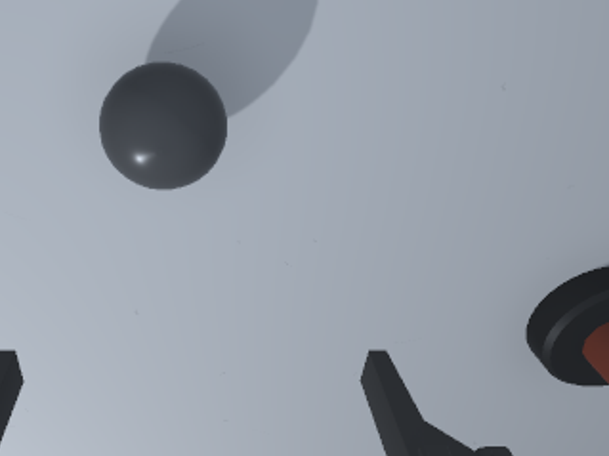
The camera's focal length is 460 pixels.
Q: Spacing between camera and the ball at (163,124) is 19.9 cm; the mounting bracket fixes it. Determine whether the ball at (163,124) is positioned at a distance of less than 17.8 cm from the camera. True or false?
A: false
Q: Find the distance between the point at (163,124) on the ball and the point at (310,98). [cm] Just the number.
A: 10.7
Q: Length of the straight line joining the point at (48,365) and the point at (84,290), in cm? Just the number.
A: 8.8
